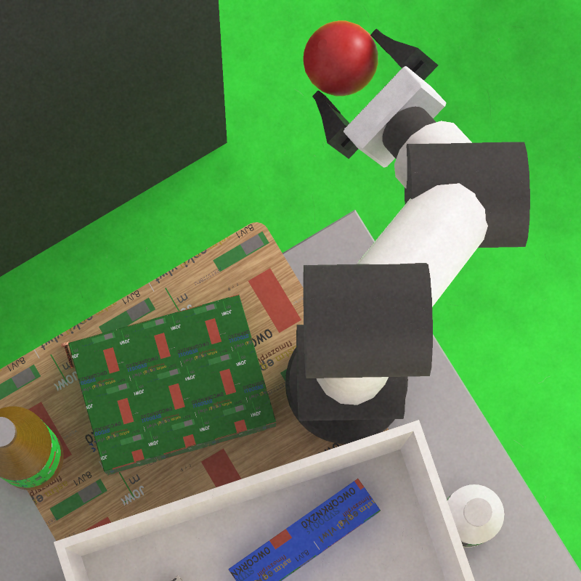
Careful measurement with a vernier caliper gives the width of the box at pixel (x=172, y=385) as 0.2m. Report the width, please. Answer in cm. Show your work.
Physical size = 20.0 cm, as given
There's nothing to calculate: the width is 20.0 cm.
